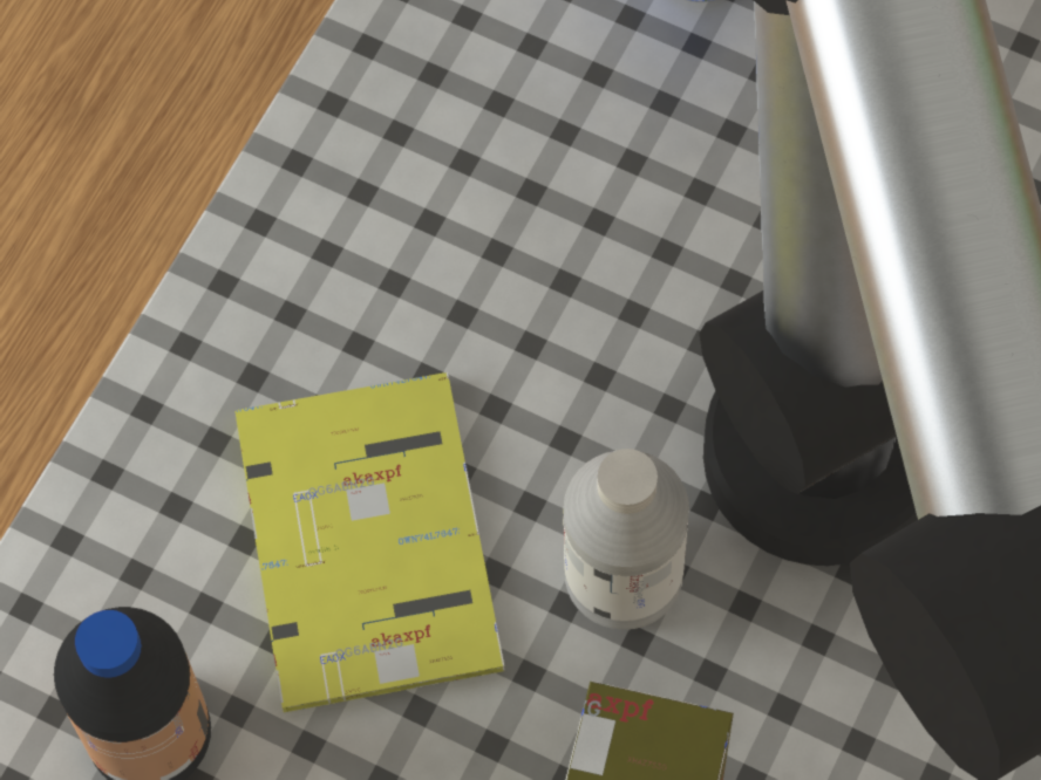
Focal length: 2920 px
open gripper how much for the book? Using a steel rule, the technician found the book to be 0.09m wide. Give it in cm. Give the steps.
Real size ≈ 9.0 cm (given)
Answer: 9.0 cm
